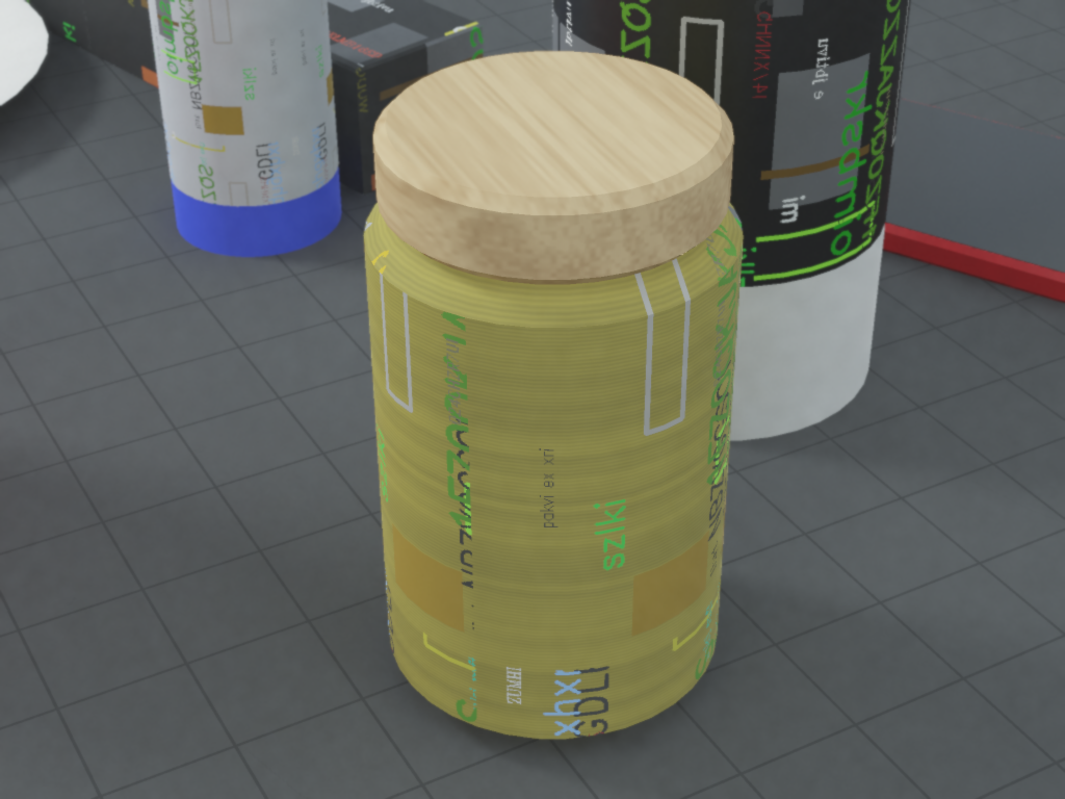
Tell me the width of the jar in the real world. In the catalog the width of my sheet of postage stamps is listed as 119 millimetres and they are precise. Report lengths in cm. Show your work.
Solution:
Distance: about 31.4 cm
Endpoints: (373, 383), (731, 406)
Apparent size = sqrt((731 - 373)^2 + (406 - 383)^2) = 359 px
Focal length: about 1860 px
Actual size = distance * apparent size / focal length = 31.4 * 359 / 1860 = 6.1 cm
